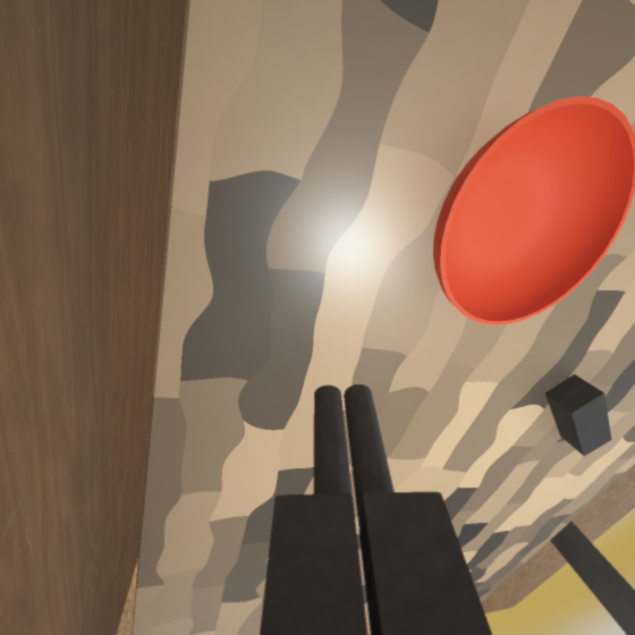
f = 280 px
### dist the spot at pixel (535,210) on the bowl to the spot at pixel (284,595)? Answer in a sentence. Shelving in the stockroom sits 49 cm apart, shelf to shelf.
The segment joining the spot at pixel (535,210) on the bowl and the spot at pixel (284,595) has a length of 27 cm.

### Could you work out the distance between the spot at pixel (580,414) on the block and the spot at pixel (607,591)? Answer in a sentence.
A straight line from the spot at pixel (580,414) on the block to the spot at pixel (607,591) would be 244 cm long.

